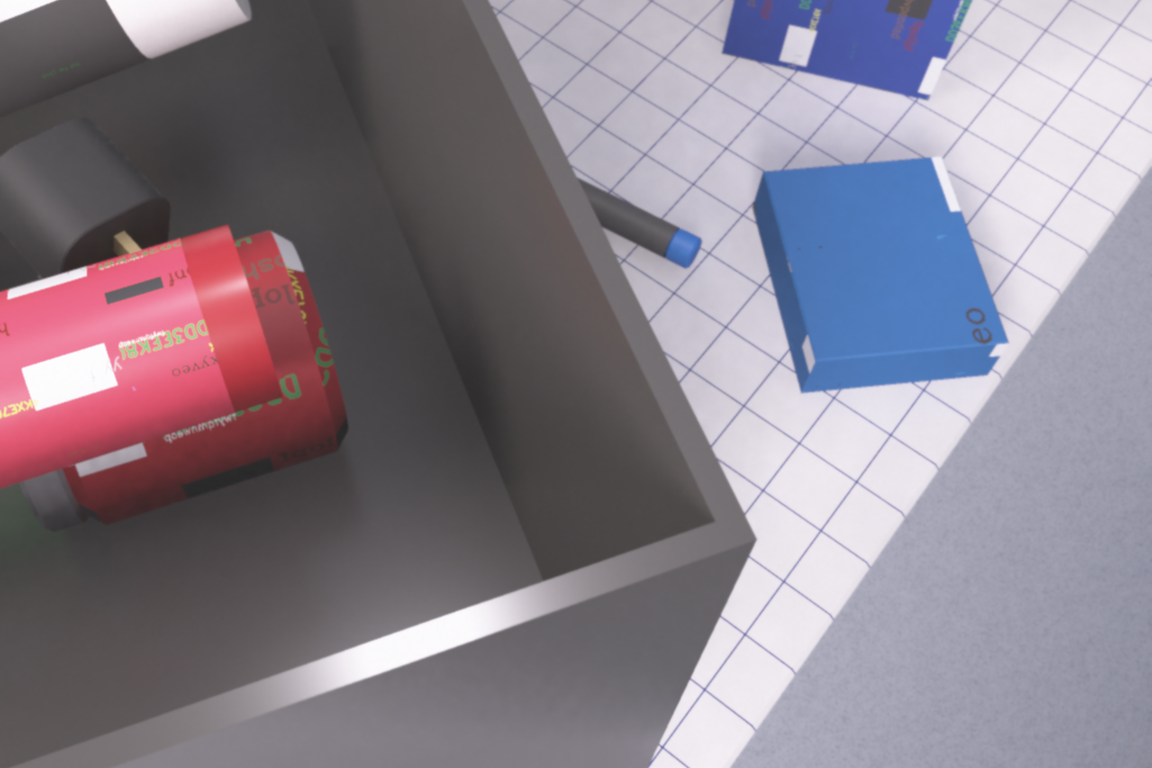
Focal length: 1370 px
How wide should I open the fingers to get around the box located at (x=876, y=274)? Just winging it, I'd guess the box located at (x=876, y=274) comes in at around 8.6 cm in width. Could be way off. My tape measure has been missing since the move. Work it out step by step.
Depth ≈ 55.9 cm
Opposite edges: (777, 299), (974, 247)
Apparent span = √((974 - 777)² + (299 - 247)²) = 204 px
True span = depth × apparent span / focal length = 55.9 × 204 / 1370 = 8.3 cm
